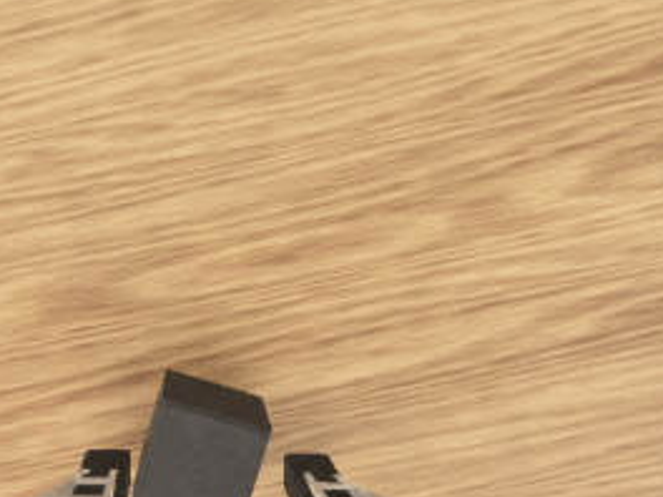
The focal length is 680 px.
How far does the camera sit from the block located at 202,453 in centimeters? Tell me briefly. About 18.2 cm.
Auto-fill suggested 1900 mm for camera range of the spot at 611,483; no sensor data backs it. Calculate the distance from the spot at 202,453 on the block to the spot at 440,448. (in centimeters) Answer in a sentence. That's roughly 8.1 cm.
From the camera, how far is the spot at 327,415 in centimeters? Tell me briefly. Roughly 22 cm.
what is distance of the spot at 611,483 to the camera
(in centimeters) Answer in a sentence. That's 24.1 cm.
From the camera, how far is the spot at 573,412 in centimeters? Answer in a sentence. It's 23.6 cm away.
